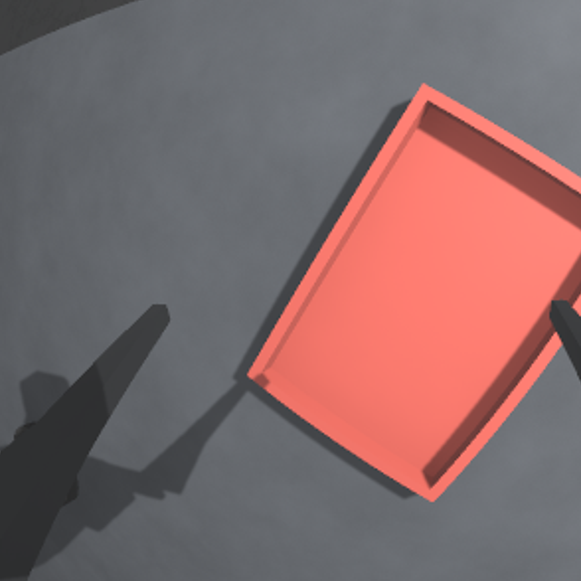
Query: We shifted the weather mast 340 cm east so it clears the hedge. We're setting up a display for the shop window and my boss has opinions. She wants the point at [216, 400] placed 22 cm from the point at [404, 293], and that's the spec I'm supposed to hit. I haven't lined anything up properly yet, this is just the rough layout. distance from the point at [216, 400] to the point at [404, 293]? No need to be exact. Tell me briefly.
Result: It's about 15 cm.
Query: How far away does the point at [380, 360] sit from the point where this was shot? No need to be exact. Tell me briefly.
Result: That's 24 cm.
